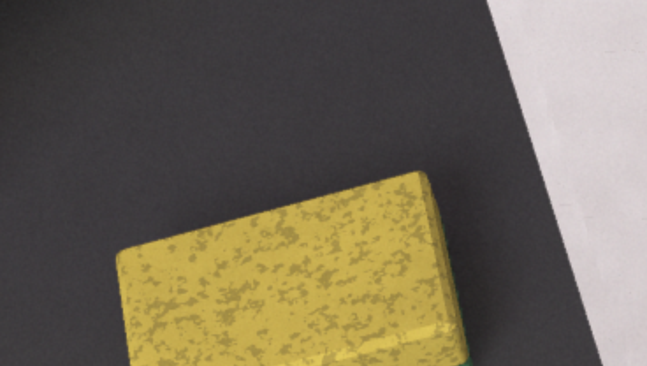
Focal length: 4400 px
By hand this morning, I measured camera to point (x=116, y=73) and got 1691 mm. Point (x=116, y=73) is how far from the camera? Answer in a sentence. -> The range from the camera to point (x=116, y=73) is 1691 mm.
